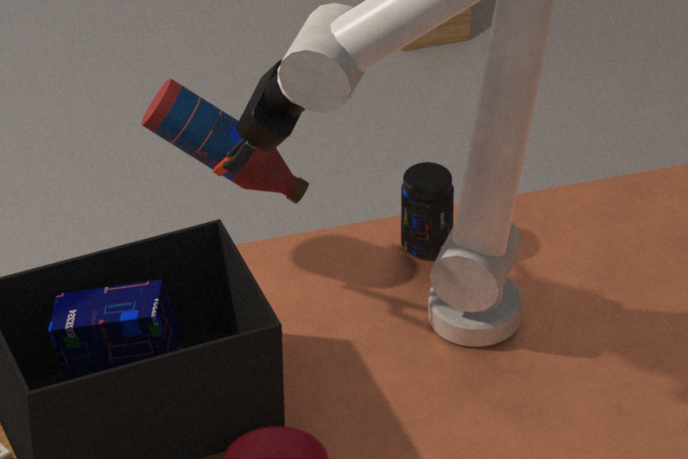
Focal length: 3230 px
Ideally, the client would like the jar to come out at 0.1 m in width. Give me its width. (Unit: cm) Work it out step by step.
Depth ≈ 392.1 cm
Edges: (401, 209), (453, 209)
Apparent size = 453 − 401 = 52 px
Actual size = depth × apparent size ÷ focal length = 392.1 × 52 ÷ 3230 = 6.3 cm
